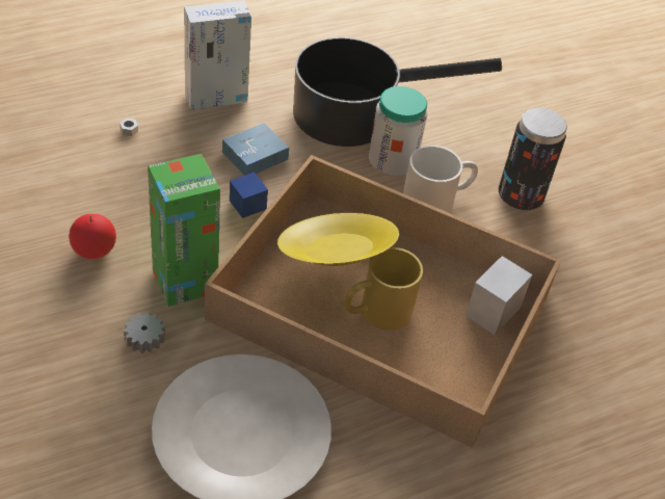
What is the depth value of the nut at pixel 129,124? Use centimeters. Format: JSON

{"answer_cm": 167}

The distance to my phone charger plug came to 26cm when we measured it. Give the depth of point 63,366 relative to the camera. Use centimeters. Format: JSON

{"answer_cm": 135}

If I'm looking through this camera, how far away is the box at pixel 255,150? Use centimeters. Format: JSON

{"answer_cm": 162}

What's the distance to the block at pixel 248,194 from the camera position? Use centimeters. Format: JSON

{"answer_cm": 154}

